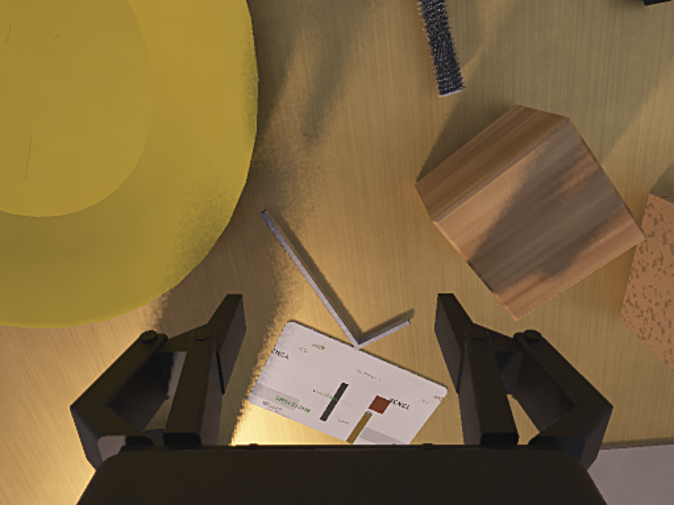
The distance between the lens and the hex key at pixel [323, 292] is 19.4 cm.
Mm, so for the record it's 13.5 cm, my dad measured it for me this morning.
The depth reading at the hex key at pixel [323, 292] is 13.5 cm.
